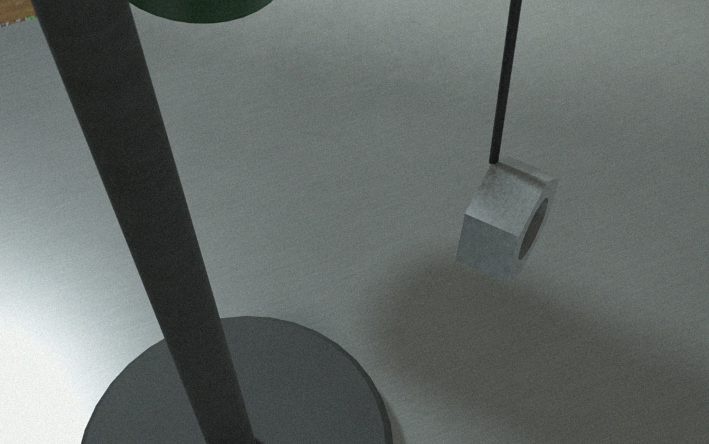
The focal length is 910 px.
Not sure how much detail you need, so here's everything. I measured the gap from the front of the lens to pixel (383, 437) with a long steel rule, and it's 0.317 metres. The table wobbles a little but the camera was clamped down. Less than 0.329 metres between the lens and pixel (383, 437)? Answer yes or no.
yes
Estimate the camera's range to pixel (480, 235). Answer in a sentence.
It's 0.248 metres away.
